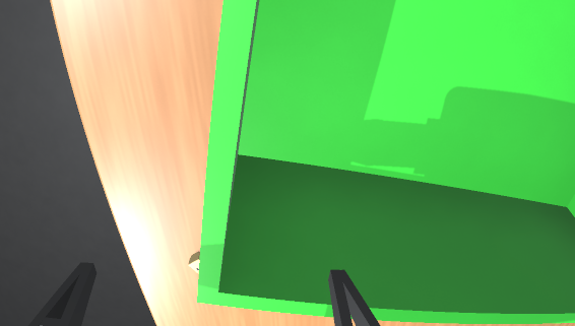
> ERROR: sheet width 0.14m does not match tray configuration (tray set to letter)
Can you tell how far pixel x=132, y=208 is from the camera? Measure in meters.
0.21m
